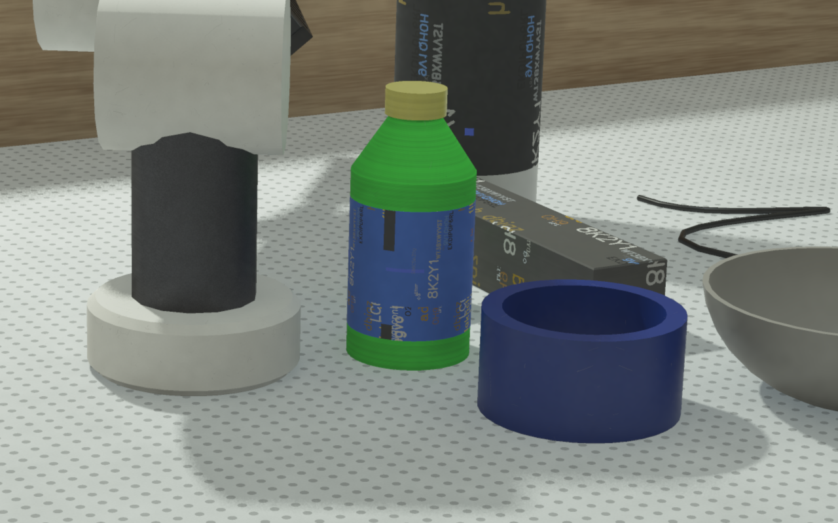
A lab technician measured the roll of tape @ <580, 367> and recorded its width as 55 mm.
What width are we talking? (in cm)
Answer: 5.5 centimeters
